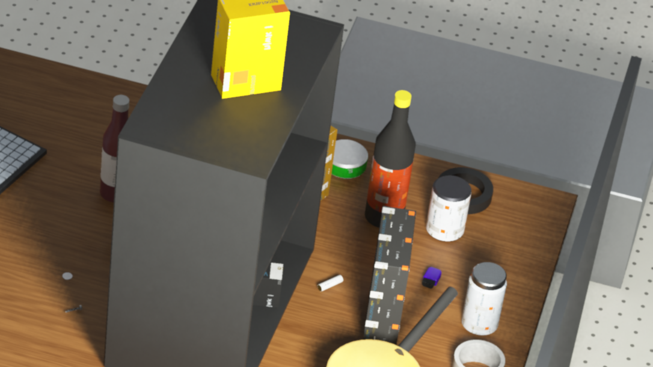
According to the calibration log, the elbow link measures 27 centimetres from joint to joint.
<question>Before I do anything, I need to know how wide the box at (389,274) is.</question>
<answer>6 centimetres.</answer>
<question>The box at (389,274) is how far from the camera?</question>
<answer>467 centimetres.</answer>
